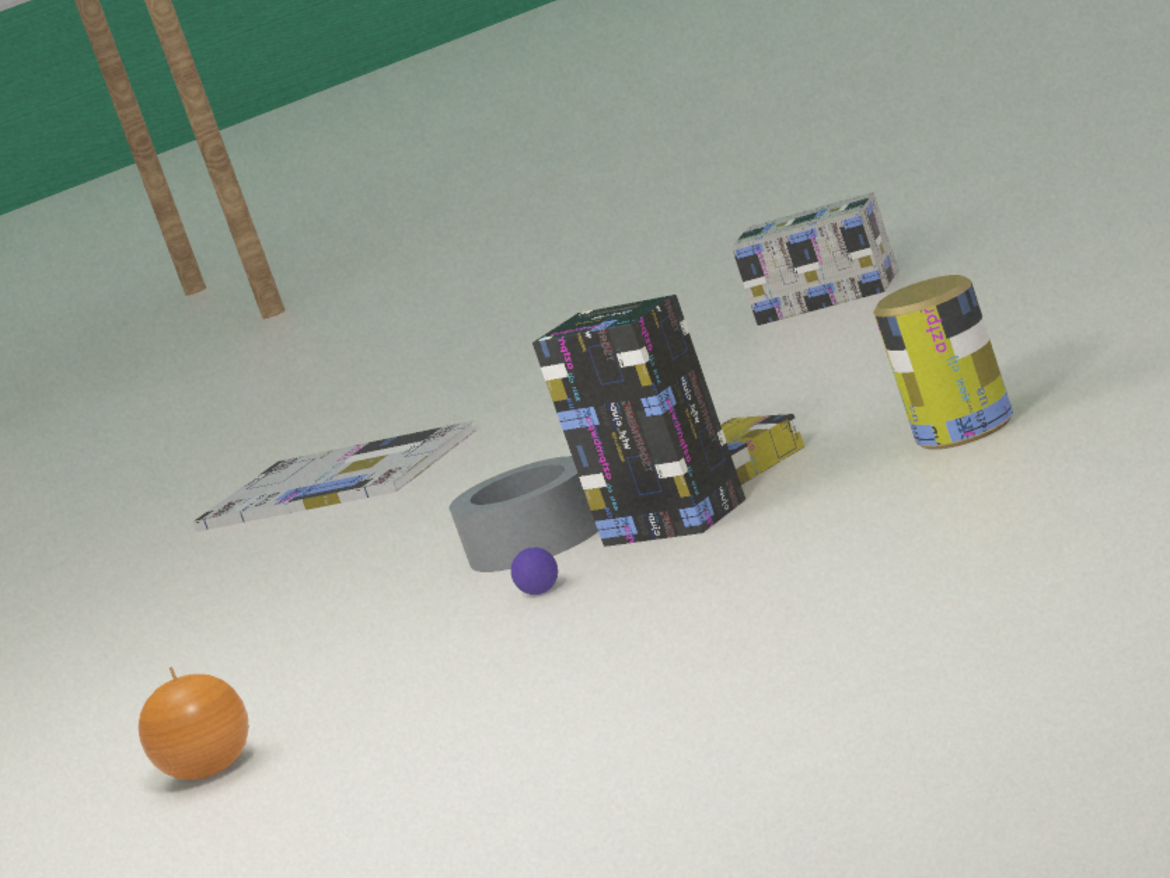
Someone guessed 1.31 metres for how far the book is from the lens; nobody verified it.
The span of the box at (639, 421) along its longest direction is 0.18 metres.
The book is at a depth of 3.08 metres.
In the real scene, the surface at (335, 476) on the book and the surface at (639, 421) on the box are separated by 0.61 metres, point to point.
